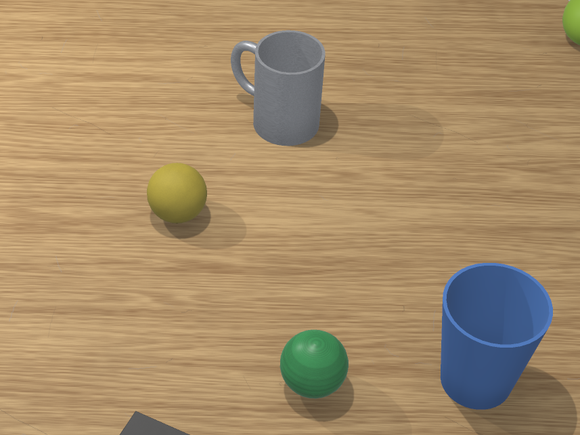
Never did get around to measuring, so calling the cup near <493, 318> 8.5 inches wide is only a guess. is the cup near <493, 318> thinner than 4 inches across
Yes

